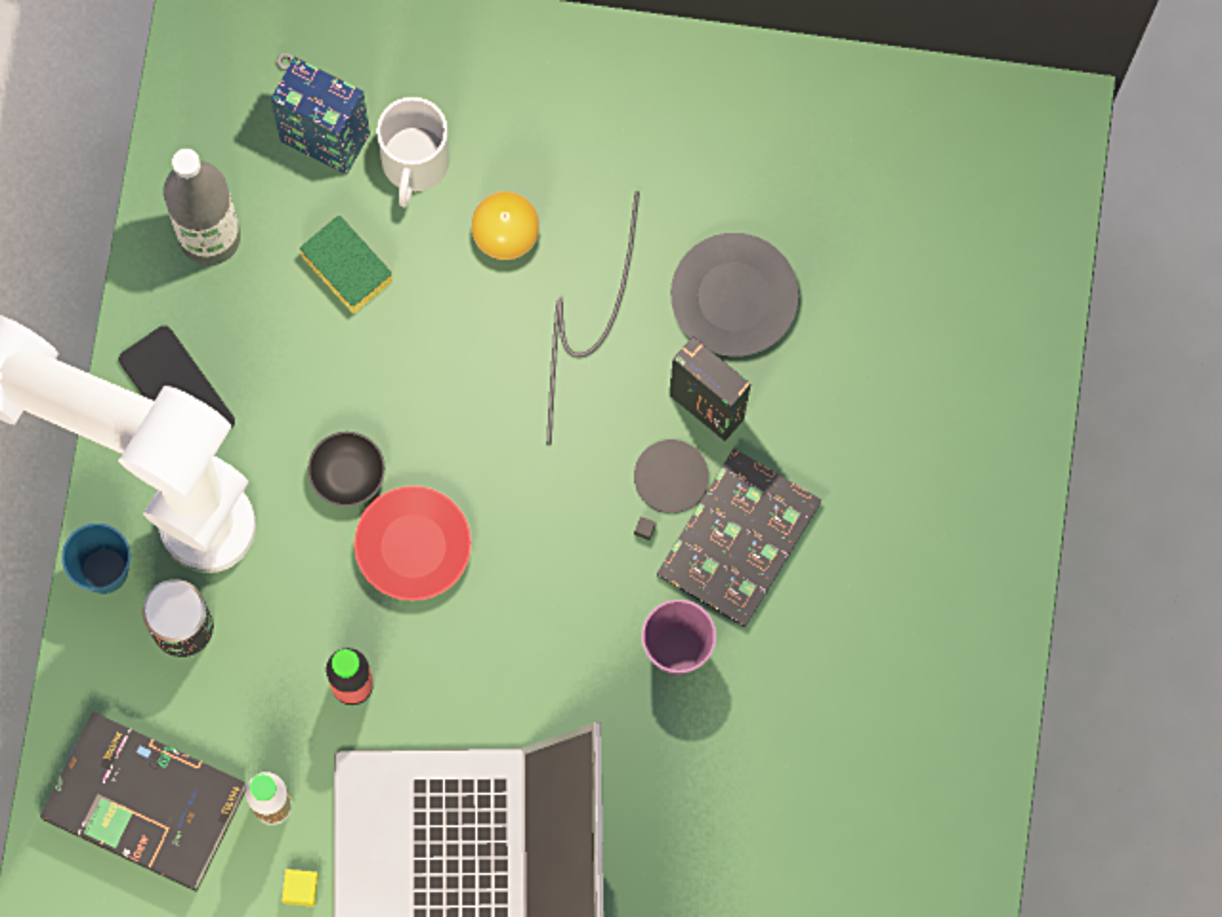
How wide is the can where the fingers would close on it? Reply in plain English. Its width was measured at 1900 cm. Roughly 7 cm. The 1900 cm figure must have the wrong number or unit.
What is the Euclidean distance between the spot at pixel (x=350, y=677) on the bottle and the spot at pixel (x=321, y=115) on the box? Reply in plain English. Somewhere around 67 cm.
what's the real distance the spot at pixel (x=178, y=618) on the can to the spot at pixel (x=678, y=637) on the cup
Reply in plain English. That's roughly 60 cm.
